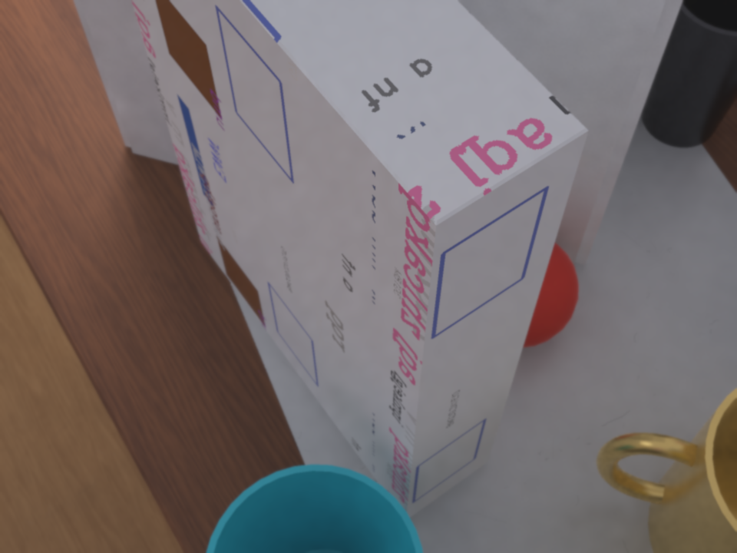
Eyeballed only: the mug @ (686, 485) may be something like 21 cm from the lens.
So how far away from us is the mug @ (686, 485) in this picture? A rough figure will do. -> 45 cm
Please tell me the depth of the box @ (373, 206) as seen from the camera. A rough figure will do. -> 30 cm
